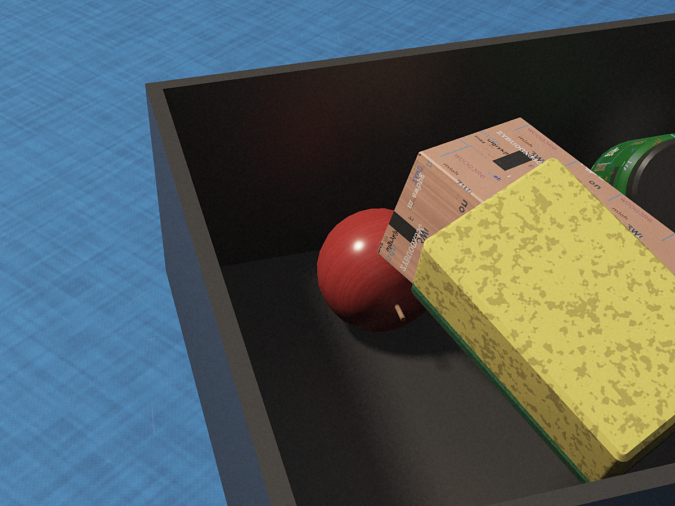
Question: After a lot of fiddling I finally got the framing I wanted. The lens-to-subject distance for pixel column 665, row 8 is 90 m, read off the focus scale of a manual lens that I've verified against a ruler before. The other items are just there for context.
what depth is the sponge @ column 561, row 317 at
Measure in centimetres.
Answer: Roughly 41.9cm.

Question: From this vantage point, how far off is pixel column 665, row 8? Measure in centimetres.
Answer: 90 m can't be right. It looks like about 90.4cm.

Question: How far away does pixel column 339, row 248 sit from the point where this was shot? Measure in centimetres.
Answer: Roughly 57cm.

